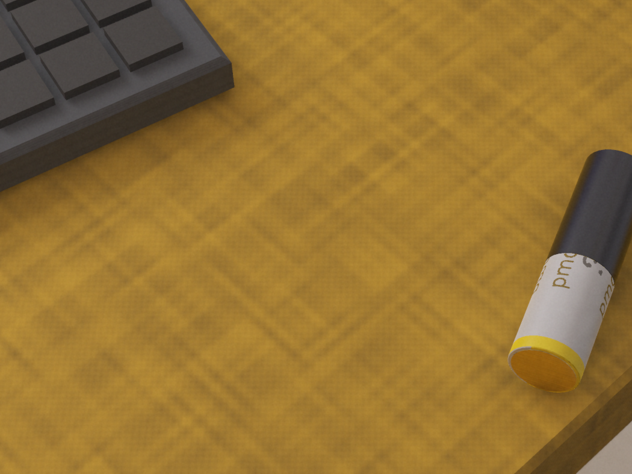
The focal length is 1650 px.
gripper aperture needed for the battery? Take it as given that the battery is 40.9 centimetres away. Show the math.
Distance: about 40.9 cm (your figure)
Endpoints: (547, 257), (615, 282)
Size in the image = sqrt((615 - 547)^2 + (282 - 257)^2) = 72 px
Actual size = distance * size in the image / focal length = 40.9 * 72 / 1650 = 1.8 cm
